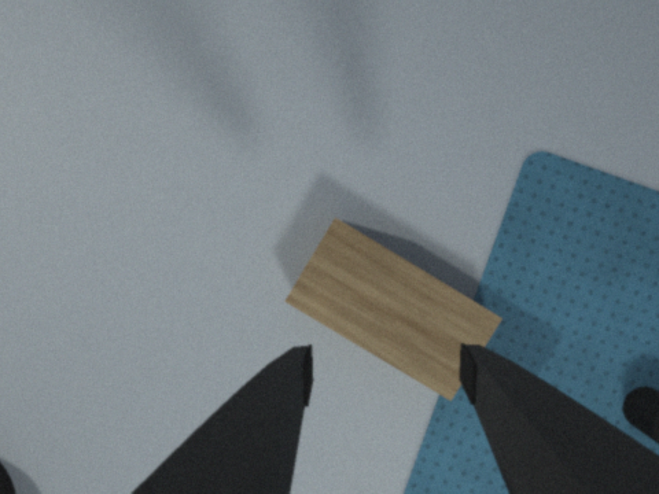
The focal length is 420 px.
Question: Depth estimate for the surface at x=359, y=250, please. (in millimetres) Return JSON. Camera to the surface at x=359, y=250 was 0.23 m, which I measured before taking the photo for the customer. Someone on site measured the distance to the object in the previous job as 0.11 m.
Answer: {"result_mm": 230}

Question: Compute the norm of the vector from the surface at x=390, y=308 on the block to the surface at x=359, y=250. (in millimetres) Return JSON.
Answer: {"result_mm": 36}

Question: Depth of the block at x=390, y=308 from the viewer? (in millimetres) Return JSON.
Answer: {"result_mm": 230}

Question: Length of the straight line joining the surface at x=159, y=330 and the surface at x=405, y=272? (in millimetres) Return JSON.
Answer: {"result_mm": 161}

